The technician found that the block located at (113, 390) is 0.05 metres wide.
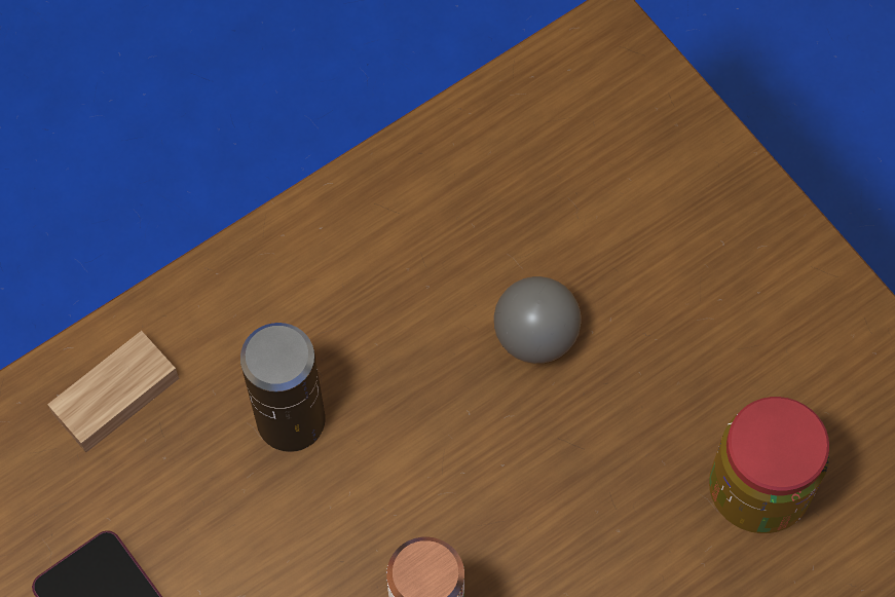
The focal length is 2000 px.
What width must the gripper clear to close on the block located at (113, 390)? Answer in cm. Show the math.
Physical size ≈ 5.0 cm (given)
Answer: 5.0 cm
